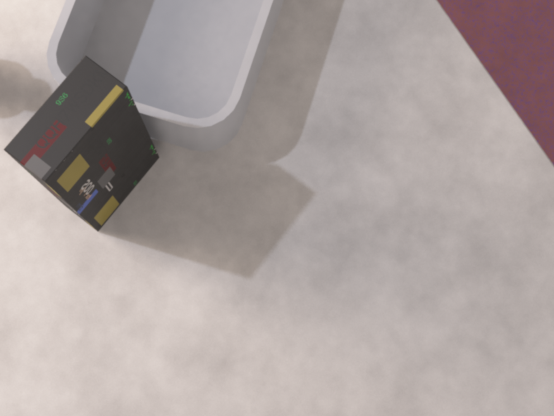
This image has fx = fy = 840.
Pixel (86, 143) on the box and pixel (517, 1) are 1.436 m apart.
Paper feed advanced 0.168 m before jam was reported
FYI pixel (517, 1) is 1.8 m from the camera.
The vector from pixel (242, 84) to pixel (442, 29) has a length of 0.215 m.
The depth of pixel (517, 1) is 1.8 m.
